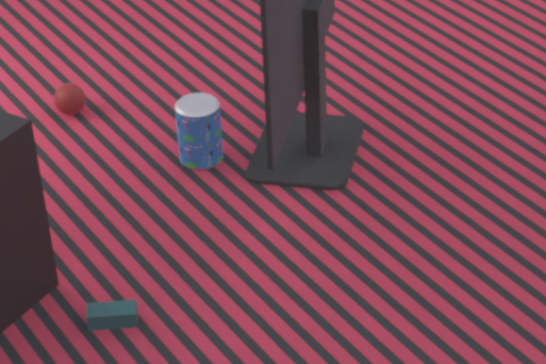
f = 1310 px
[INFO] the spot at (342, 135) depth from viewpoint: 2.23 m
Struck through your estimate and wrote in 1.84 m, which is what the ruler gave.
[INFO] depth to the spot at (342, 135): 1.84 m
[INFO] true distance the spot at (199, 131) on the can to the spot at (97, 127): 0.21 m
